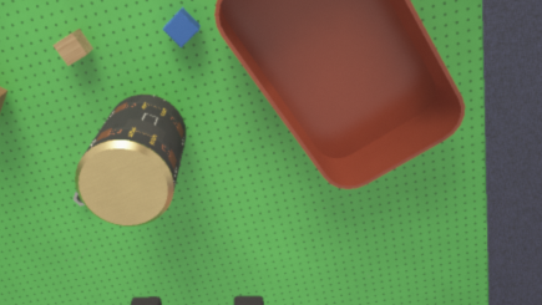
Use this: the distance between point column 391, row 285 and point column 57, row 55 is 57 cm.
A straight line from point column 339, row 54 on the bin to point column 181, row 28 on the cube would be 18.7 cm long.
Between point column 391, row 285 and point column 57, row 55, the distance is 57 cm.
